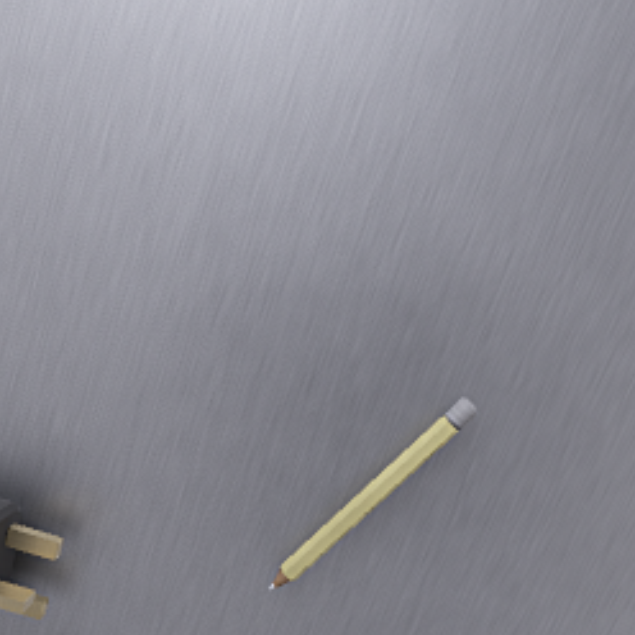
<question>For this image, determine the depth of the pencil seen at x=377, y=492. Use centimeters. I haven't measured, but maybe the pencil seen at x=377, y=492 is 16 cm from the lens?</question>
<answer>20</answer>
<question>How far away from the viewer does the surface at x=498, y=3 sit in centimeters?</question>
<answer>20.6</answer>
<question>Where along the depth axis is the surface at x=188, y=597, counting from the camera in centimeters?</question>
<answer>20.7</answer>
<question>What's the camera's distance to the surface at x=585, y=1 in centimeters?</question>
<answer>20.6</answer>
